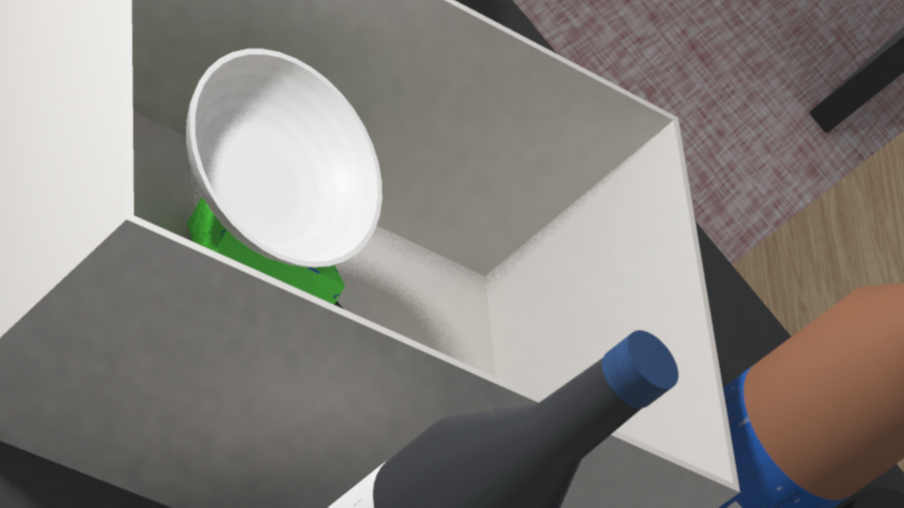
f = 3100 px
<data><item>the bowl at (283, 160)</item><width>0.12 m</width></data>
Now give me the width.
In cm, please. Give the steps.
Actual size ≈ 12.0 cm (your figure)
So the width is 12.0 cm.
